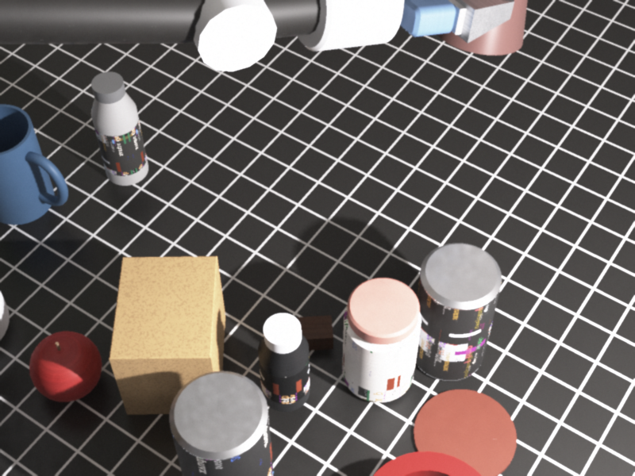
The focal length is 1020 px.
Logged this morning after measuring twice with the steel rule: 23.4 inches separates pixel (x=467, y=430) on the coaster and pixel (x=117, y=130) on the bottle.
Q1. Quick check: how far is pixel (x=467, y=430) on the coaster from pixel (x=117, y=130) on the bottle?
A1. 23.4 inches

